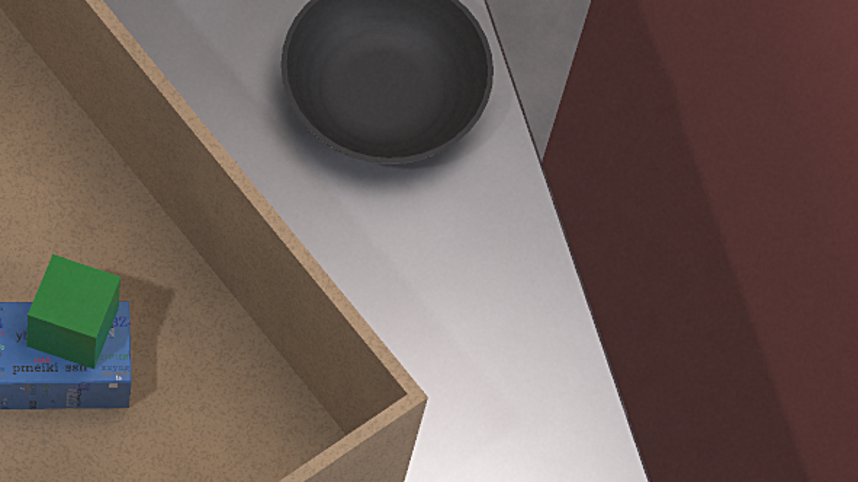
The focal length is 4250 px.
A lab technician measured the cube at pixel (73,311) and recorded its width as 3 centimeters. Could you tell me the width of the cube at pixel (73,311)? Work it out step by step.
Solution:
Real size = 3.0 cm (from the question)
So the width is 3.0 cm.
